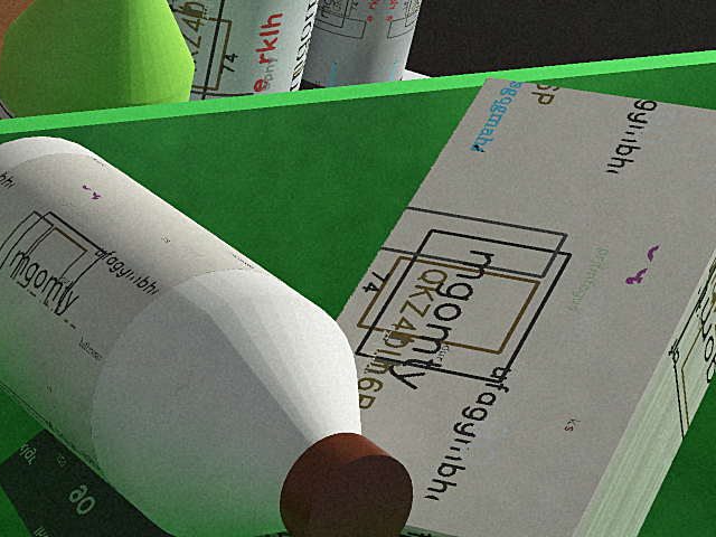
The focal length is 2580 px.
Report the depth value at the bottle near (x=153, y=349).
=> approximately 63.9 centimetres
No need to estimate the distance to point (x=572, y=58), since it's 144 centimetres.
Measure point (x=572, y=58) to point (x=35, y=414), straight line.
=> approximately 79.1 centimetres
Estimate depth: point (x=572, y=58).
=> 144 centimetres
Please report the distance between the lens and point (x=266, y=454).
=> approximately 62.5 centimetres
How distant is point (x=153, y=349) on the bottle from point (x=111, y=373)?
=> approximately 1.5 centimetres
